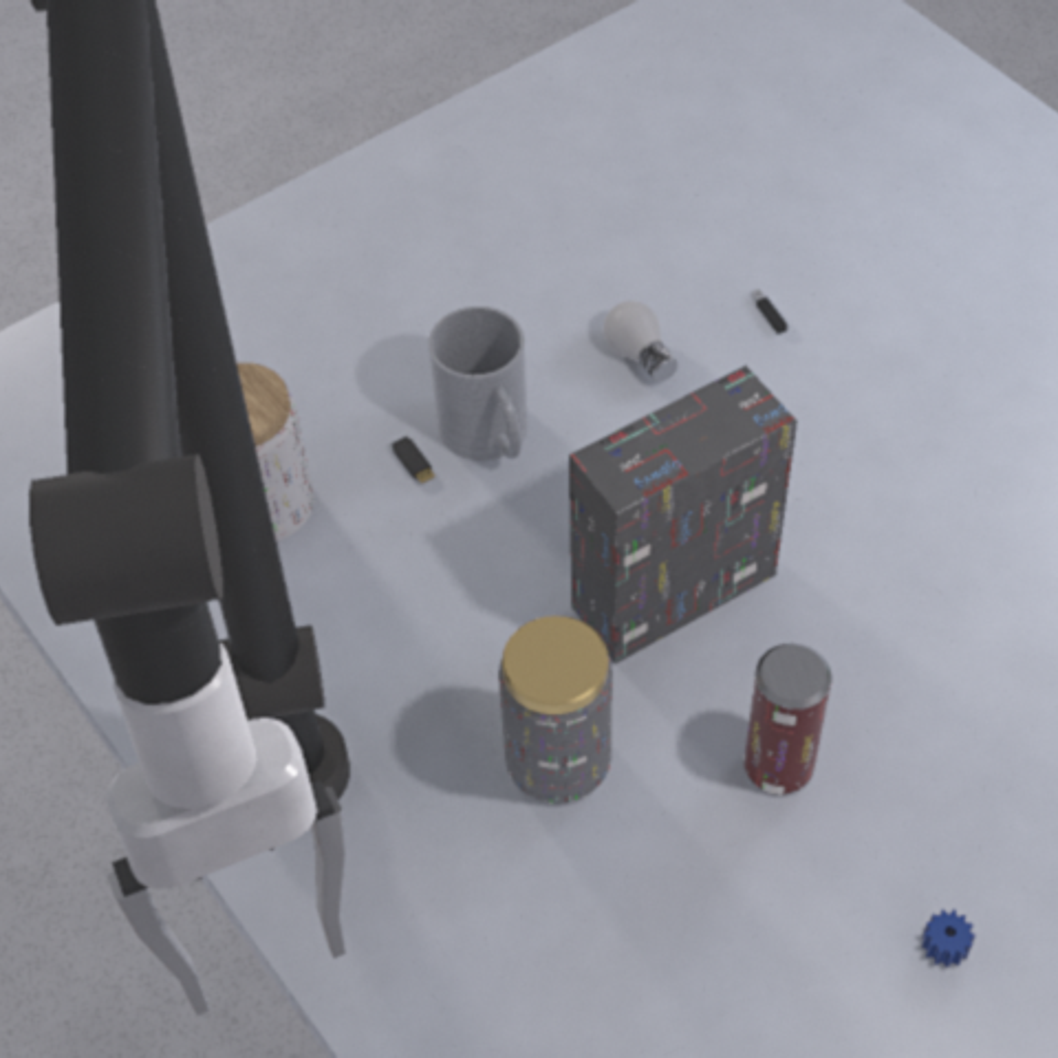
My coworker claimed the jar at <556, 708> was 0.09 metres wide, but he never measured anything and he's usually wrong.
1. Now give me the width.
0.08 metres.
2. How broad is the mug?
0.08 metres.
